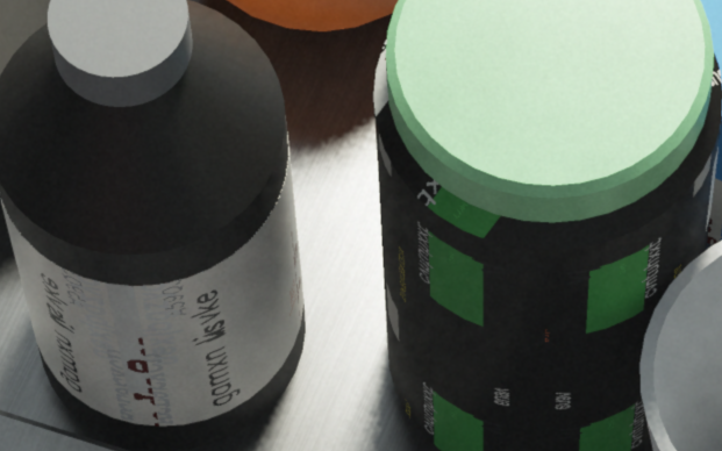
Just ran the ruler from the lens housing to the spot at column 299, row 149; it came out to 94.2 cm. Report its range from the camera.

94.2 cm.

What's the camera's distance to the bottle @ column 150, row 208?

80.4 cm.

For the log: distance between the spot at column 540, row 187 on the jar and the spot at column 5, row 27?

23.6 cm.

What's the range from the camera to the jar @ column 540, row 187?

76.4 cm.

